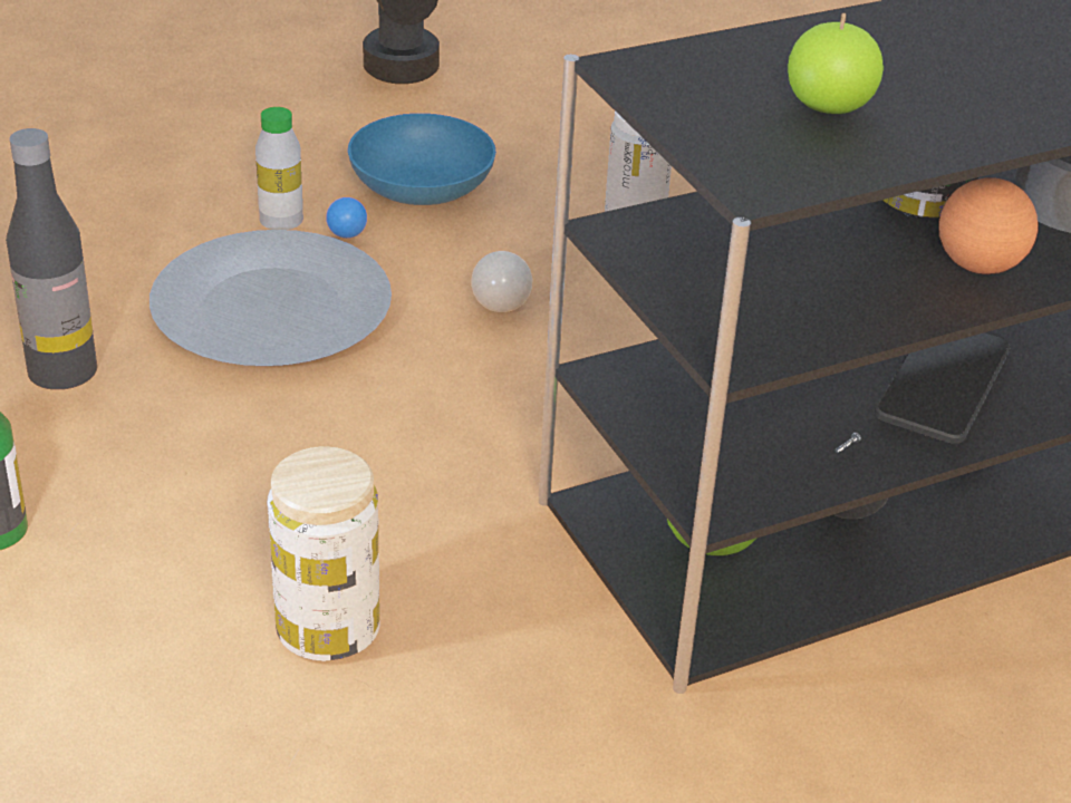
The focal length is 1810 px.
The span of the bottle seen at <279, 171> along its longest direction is 0.12 metres.
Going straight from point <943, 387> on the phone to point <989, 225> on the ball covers 0.18 metres.
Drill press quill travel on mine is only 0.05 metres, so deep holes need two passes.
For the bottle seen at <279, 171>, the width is 0.04 metres.
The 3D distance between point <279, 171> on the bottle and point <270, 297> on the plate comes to 0.14 metres.
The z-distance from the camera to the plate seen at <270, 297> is 1.68 metres.
